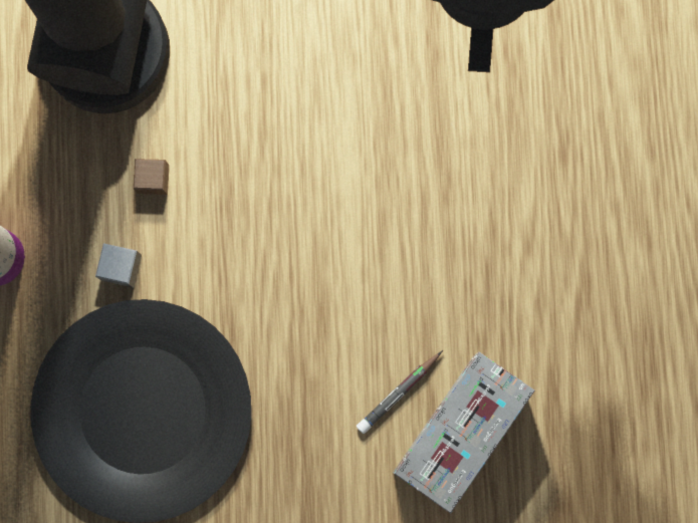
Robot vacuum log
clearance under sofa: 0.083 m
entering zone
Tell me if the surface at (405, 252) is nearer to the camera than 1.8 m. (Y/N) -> Y.
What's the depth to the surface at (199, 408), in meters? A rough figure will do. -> 1.4 m.
